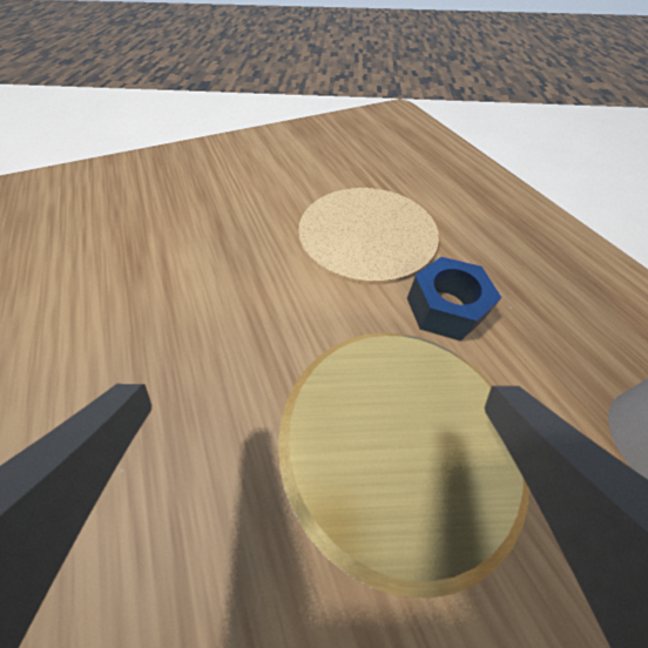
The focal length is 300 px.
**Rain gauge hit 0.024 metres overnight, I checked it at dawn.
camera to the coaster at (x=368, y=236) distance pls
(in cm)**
That's 20.2 centimetres.

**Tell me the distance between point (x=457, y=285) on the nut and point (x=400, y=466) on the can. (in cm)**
It comes to 11.5 centimetres.

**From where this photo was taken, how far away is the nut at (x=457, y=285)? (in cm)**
The camera is 17.3 centimetres from the nut at (x=457, y=285).

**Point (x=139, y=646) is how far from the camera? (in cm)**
Its depth is about 9.8 centimetres.

